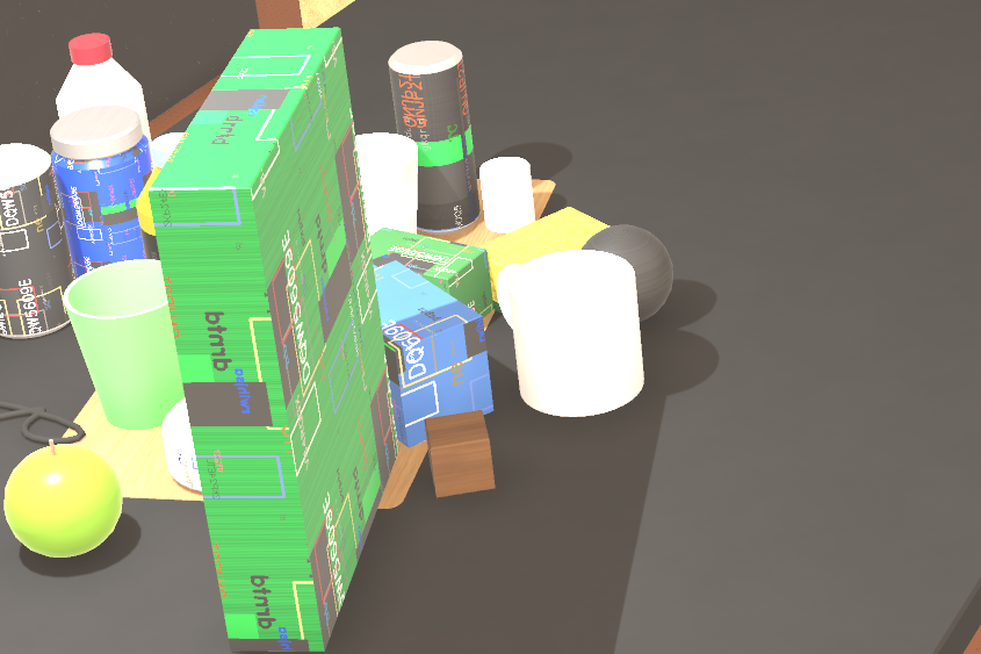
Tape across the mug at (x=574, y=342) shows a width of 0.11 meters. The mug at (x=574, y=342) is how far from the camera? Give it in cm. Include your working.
Actual size ≈ 11.0 cm (from the question)
Opposite edges: (514, 342), (638, 324)
Size in pixels = √((638 − 514)² + (342 − 324)²) = 125 px
Focal length ≈ 2560 px
Depth = focal length × actual size / size in pixels = 2560 × 11.0 / 125 = 225.3 cm
